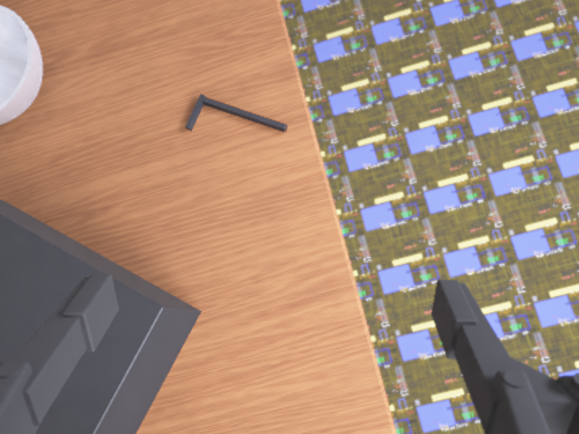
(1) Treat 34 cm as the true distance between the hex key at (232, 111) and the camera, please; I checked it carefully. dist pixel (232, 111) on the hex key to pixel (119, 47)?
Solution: 10.9 cm
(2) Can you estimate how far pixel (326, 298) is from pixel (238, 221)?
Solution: 7.9 cm
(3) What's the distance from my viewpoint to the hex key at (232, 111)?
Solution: 34 cm
